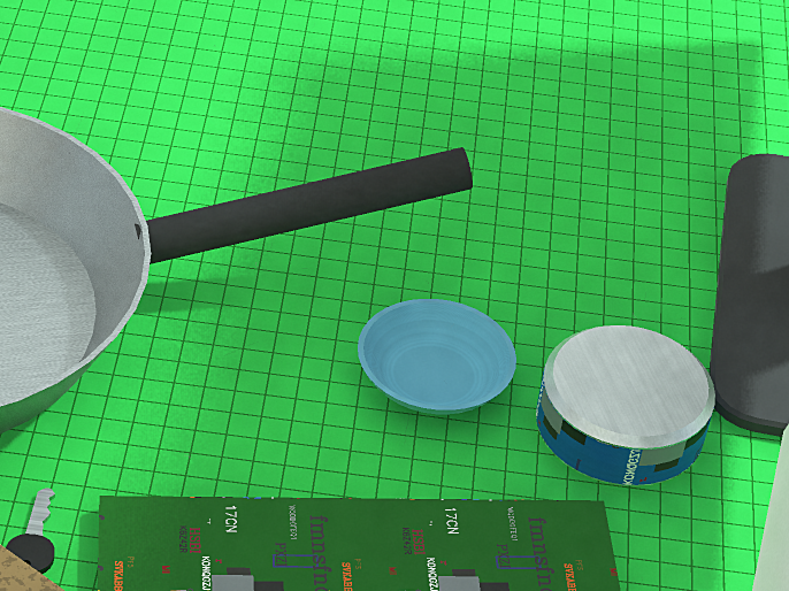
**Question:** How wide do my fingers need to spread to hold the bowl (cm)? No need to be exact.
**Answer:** 8

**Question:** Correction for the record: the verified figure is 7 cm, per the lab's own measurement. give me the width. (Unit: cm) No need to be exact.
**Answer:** 7

